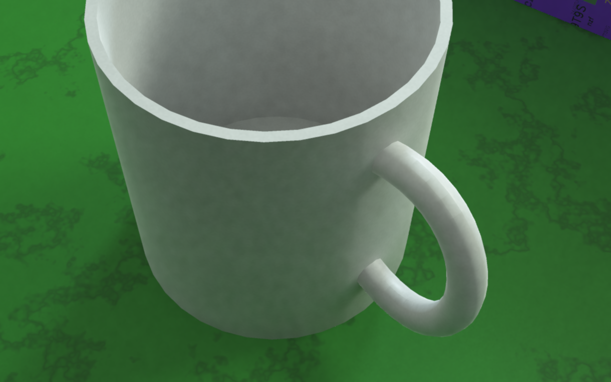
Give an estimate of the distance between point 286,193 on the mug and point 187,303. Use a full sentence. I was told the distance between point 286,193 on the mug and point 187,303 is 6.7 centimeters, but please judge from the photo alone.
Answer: In the real scene, point 286,193 on the mug and point 187,303 are separated by 7.9 centimeters, point to point.
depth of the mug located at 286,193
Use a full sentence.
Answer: The mug located at 286,193 has a depth from the camera of 19.9 centimeters.
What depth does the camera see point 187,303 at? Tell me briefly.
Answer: The depth at point 187,303 is 26.2 centimeters.
